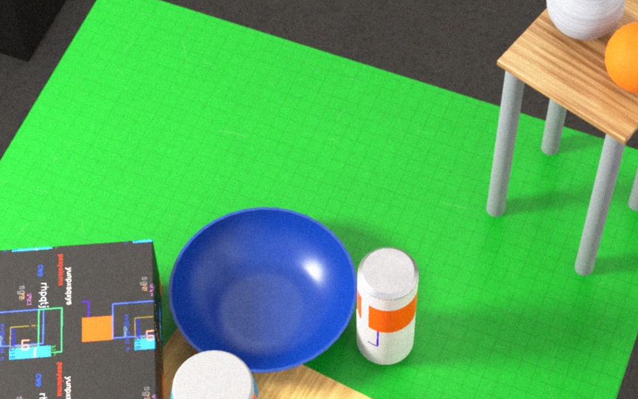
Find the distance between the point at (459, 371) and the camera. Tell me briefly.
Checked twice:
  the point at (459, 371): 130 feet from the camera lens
I think there's been a mix-up: it looks like 5 feet, not 130 feet.
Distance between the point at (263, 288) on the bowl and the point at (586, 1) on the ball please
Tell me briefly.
Roughly 1.4 feet.
